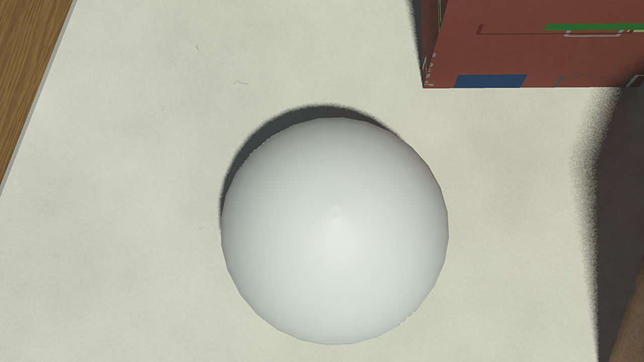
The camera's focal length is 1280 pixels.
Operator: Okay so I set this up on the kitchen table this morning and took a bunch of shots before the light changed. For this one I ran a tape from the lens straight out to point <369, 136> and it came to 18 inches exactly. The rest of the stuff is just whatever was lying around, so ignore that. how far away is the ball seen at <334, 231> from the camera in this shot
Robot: Around 17.2 inches
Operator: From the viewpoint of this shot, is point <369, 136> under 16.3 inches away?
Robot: Nope
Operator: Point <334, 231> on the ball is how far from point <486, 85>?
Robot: Around 4.9 inches
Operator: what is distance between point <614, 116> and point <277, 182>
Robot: Around 6.4 inches
